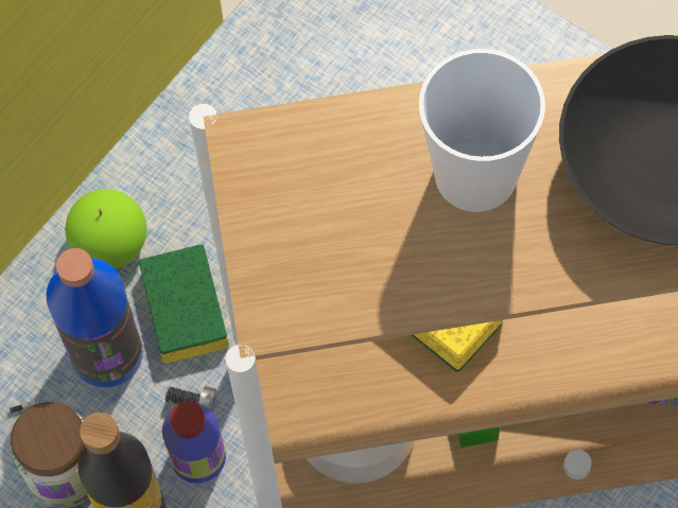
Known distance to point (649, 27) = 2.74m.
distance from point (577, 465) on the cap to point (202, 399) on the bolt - 0.34m
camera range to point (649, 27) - 2.74m
